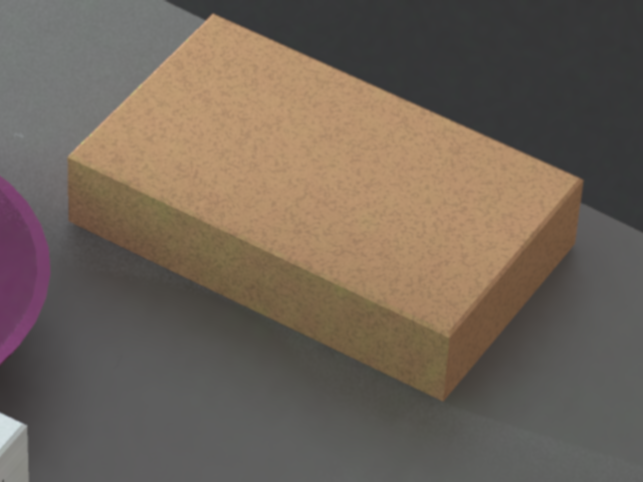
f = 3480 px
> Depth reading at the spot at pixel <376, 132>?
833 millimetres.
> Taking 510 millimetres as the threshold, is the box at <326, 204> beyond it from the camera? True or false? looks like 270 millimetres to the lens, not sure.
True.
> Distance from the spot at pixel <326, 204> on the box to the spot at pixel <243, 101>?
40 millimetres.
